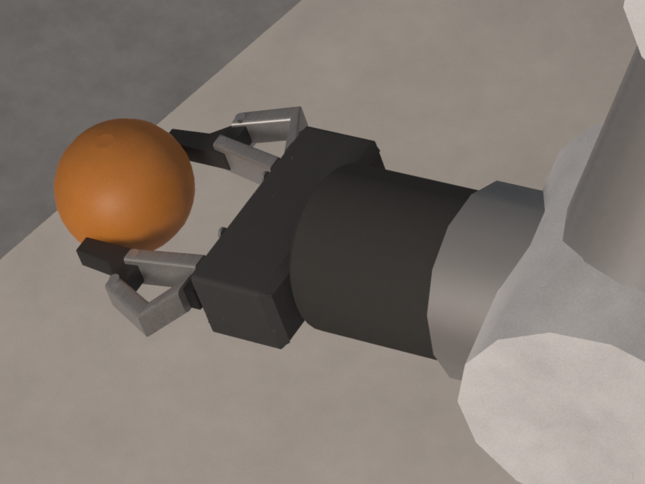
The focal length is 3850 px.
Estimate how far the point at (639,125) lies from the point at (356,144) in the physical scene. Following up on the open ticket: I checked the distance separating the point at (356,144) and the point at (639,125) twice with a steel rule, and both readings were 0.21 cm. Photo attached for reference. 0.21 cm can't be right. It looks like about 0.21 meters.
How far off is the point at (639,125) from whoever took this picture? 1.41 meters.
